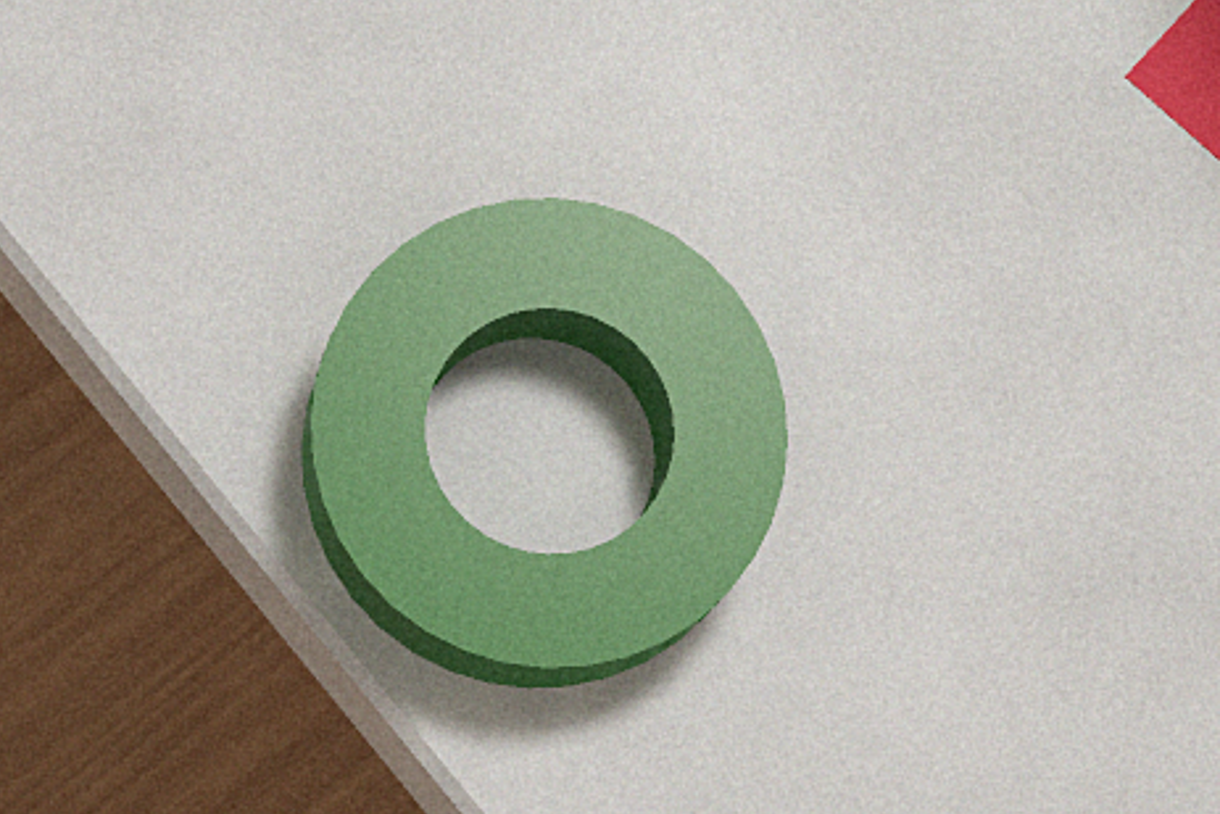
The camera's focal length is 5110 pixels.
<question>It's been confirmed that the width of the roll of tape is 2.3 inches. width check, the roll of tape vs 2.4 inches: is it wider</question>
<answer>Nope.</answer>
